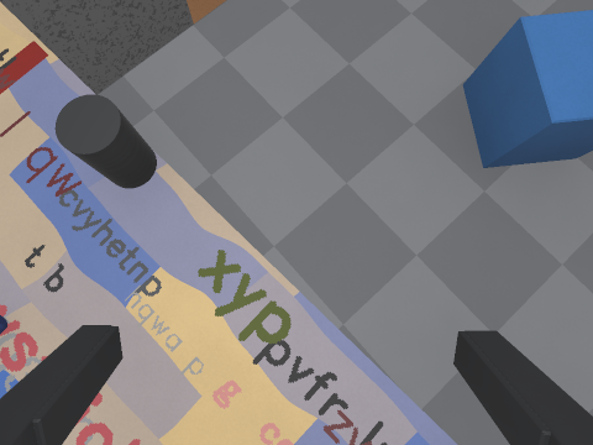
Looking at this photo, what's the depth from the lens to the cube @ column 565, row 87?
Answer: Depth: 10.3 cm.
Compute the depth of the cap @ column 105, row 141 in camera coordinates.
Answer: 9.6 cm, roughly.
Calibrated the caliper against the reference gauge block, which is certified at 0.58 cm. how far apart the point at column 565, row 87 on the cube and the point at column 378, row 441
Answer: 11.7 cm or so.
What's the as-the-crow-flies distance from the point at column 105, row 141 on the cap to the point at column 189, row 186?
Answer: About 3.5 cm apart.
